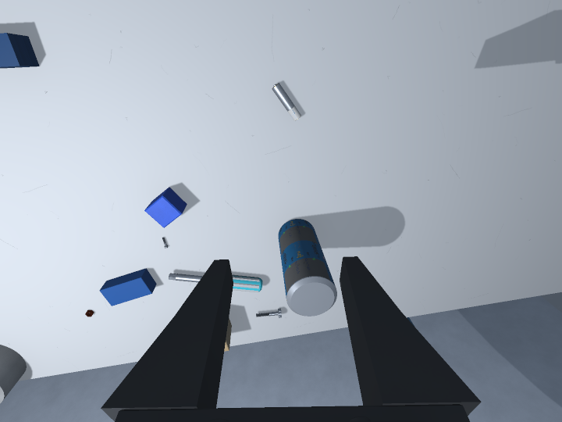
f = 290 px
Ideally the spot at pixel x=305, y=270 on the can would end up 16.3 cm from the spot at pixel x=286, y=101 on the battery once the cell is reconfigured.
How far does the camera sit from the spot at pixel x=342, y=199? Approximately 39.7 cm
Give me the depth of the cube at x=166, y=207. Approximately 34.9 cm
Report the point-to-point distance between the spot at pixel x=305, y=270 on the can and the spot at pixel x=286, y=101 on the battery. Approximately 18.7 cm
